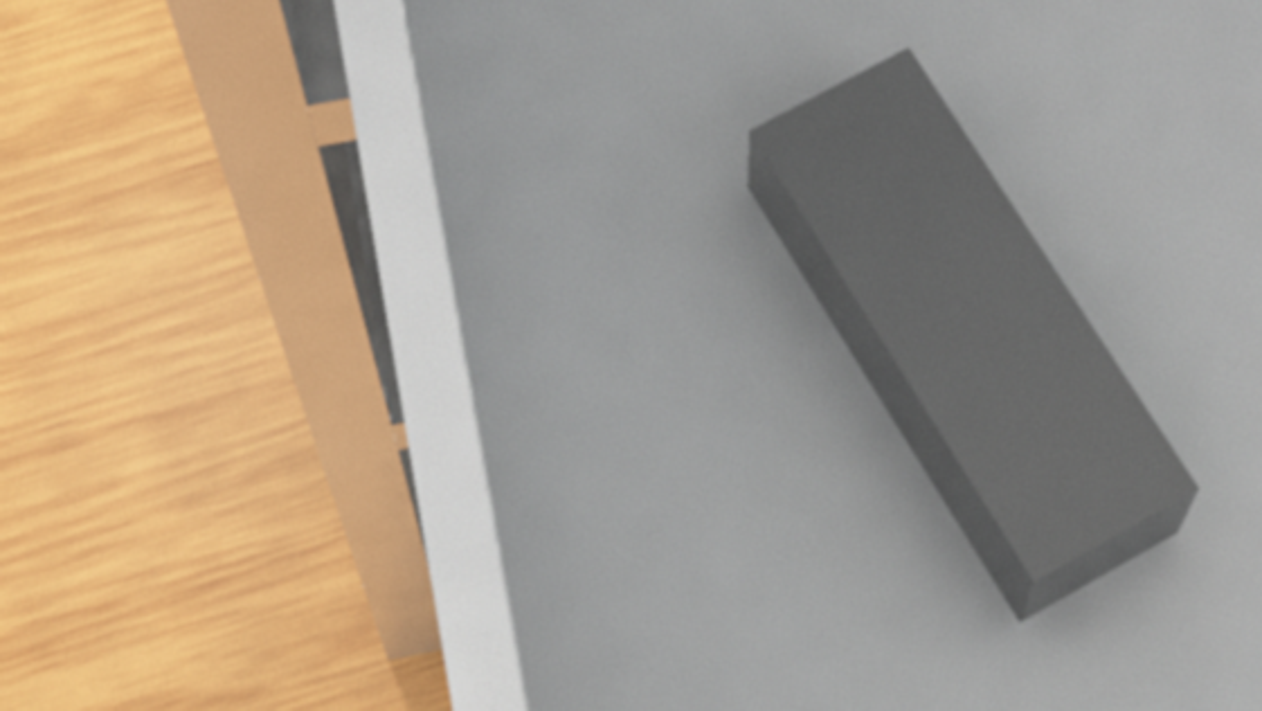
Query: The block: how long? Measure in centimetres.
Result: 8.3 cm
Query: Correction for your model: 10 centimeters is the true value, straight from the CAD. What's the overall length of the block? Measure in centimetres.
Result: 10 cm
